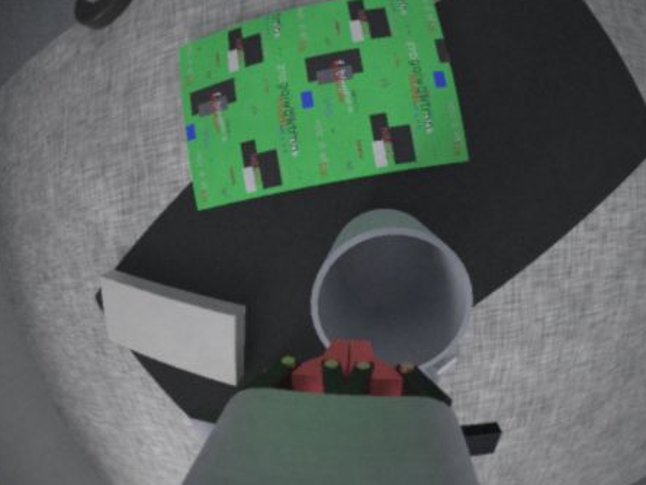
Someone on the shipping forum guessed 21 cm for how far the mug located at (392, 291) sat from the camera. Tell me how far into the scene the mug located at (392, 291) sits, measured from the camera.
22.2 cm
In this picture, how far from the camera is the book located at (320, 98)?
19.6 cm
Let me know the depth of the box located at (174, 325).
23.7 cm
